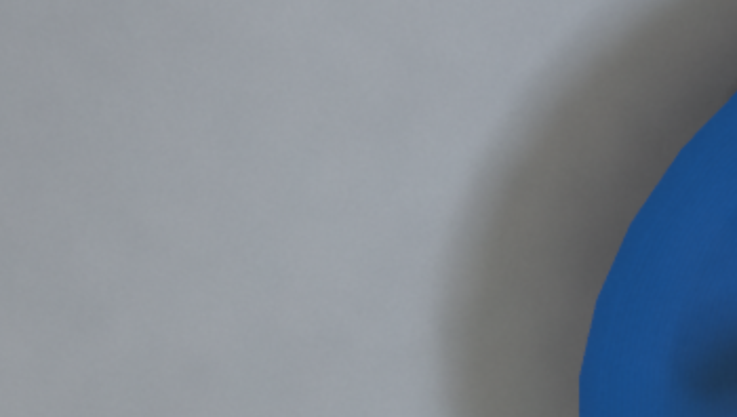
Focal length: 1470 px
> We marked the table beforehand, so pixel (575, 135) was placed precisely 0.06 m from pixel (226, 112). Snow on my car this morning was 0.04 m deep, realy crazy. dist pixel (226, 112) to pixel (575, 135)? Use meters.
0.06 m.
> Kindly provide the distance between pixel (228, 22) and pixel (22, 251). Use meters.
Roughly 0.06 m.
